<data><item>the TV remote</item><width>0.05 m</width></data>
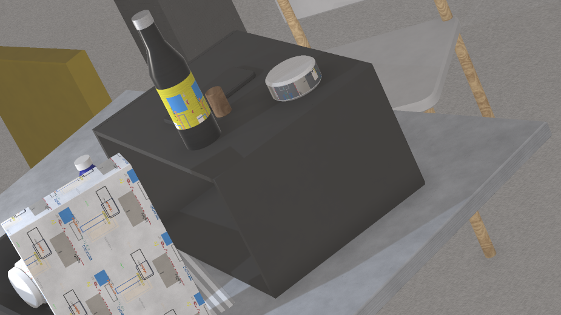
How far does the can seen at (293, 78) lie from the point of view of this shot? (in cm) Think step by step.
True size ≈ 8.3 cm
Edge pixels: (269, 90), (317, 66)
Apparent size = √((317 − 269)² + (90 − 66)²) = 54 px
Focal length ≈ 1670 px
Depth = focal length × true size / apparent size = 1670 × 8.3 / 54 = 256.7 cm
